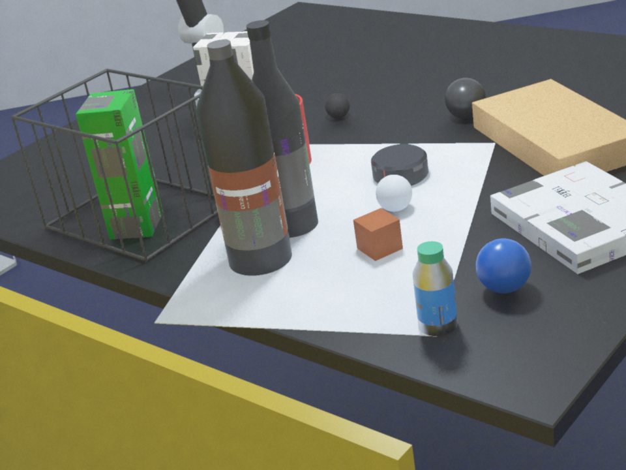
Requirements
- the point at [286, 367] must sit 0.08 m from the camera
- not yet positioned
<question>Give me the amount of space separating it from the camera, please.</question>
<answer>2.36 m</answer>
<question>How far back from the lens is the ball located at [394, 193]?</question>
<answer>1.51 m</answer>
